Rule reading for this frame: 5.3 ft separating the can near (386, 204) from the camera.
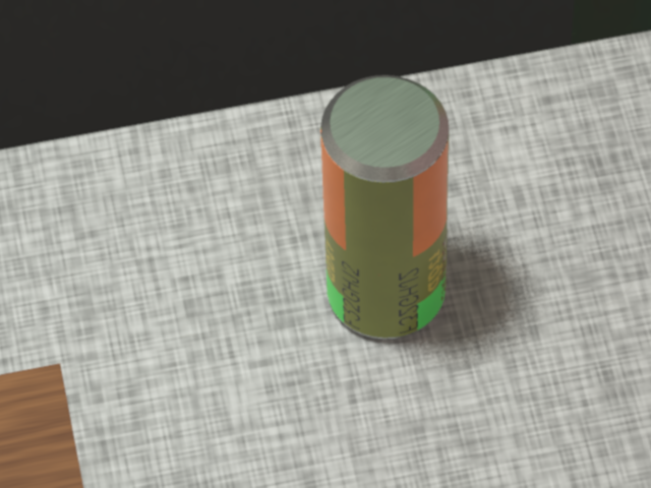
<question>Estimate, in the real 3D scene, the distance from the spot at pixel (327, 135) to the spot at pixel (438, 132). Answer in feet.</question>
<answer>The spot at pixel (327, 135) and the spot at pixel (438, 132) are 0.2 ft apart.</answer>
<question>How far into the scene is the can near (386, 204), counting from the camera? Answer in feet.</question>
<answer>Measured from the camera, the can near (386, 204) is 5.3 ft away.</answer>
